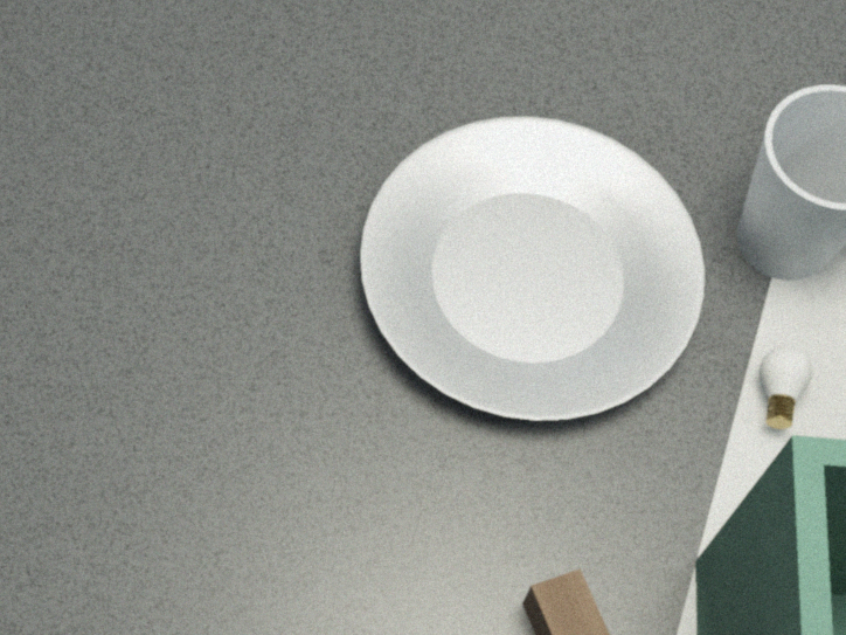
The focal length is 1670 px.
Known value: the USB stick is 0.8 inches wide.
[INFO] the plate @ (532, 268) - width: 7.2 inches
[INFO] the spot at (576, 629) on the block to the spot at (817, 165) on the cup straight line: 11.6 inches
